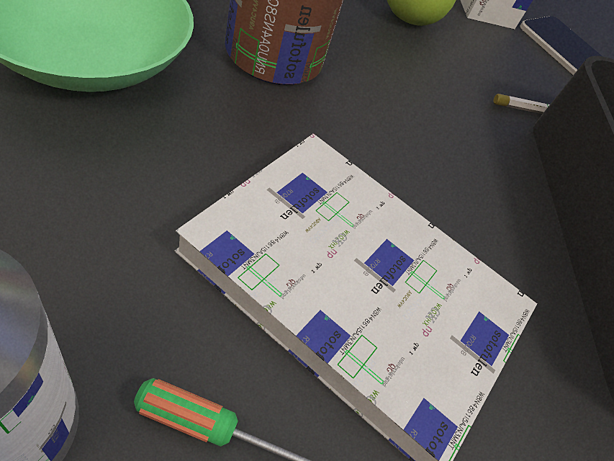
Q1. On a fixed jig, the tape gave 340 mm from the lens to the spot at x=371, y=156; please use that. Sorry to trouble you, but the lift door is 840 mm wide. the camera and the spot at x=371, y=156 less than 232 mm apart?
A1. no

